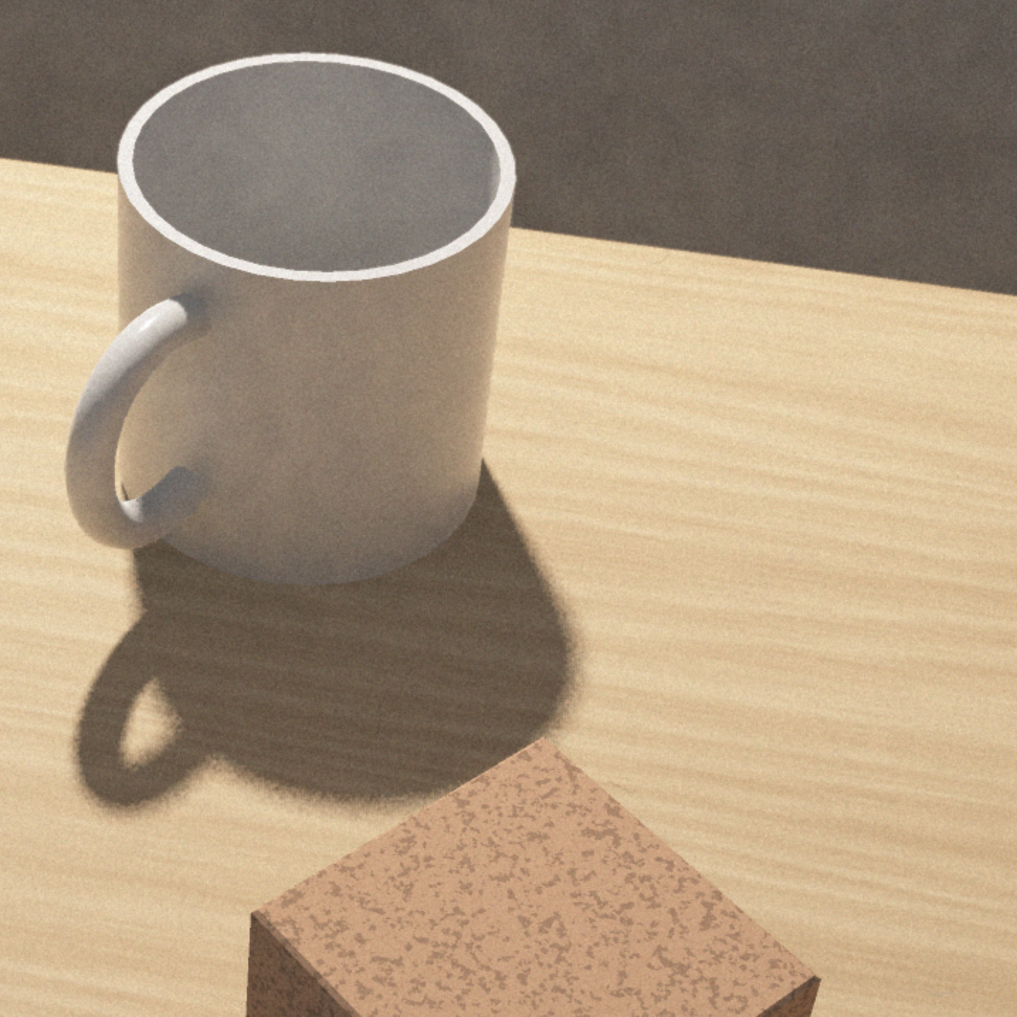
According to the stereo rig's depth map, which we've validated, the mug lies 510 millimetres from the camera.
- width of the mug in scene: 80 millimetres.
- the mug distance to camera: 510 millimetres.
